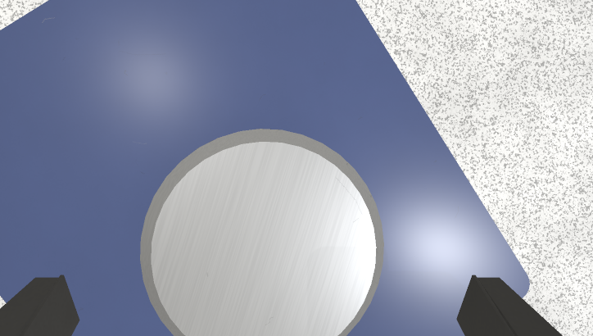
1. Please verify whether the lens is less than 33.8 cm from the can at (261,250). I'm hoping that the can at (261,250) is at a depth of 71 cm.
yep
